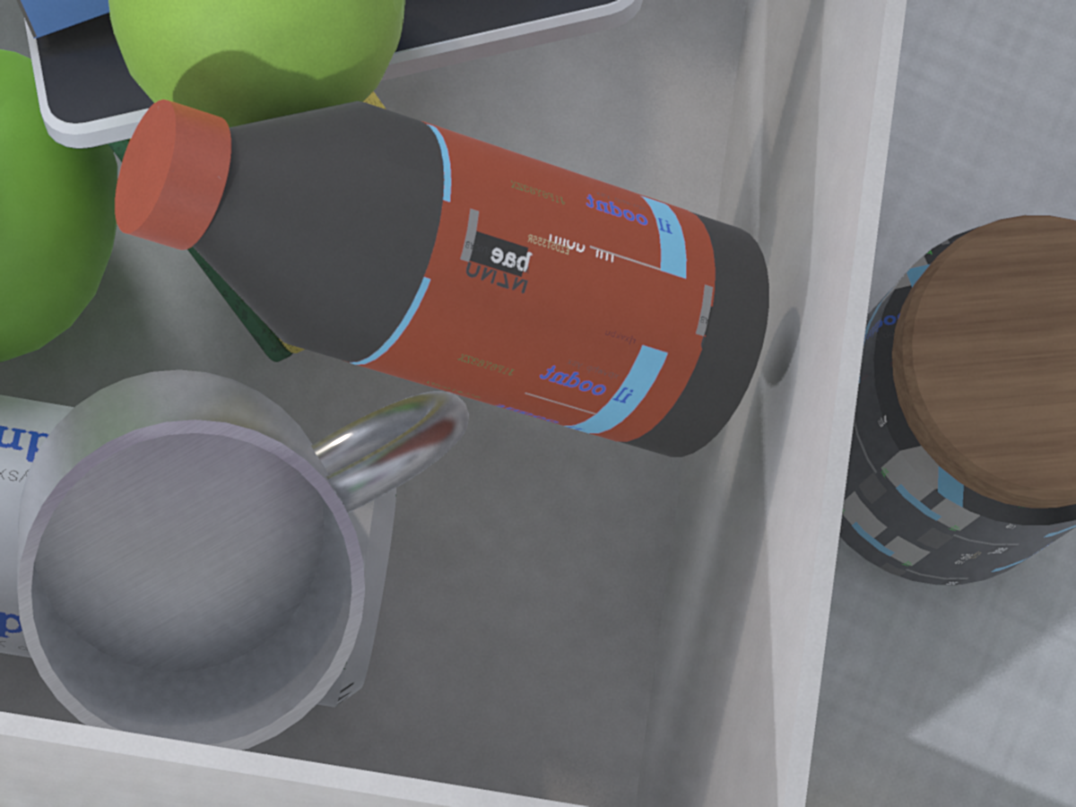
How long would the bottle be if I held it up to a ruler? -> Approx. 149 mm.
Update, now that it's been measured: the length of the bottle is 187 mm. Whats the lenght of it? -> 187 mm.
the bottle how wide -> Approx. 69 mm.
